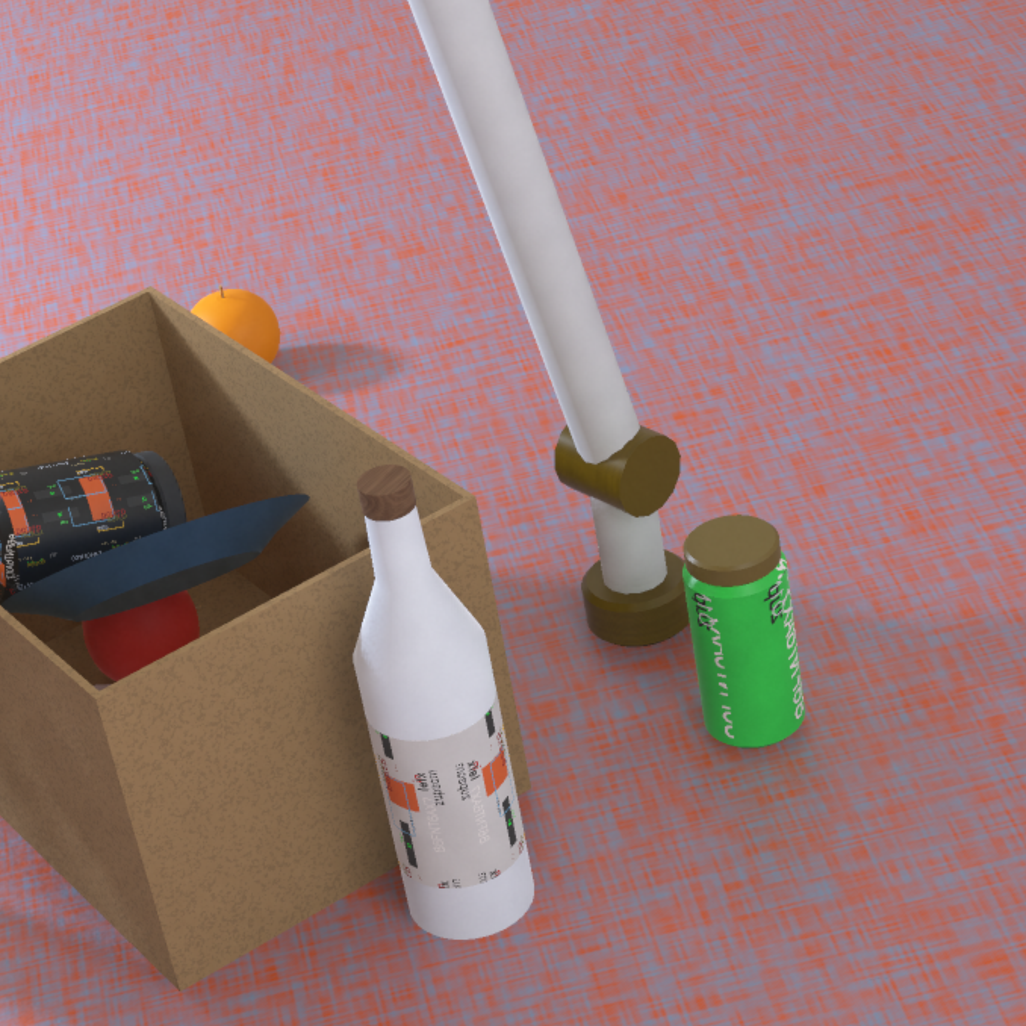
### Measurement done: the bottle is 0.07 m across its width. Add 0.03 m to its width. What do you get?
It works out to 0.1 m.

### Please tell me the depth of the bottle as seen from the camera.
1.63 m from the camera.

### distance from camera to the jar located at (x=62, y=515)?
1.82 m from the camera.

